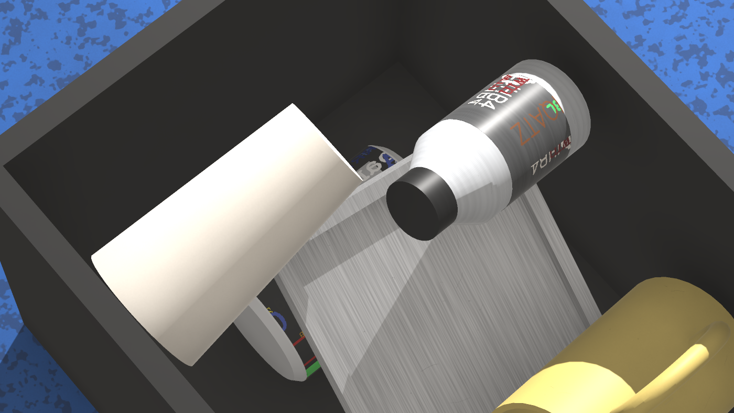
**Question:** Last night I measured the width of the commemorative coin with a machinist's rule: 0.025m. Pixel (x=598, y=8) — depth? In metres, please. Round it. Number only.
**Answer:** 1.29

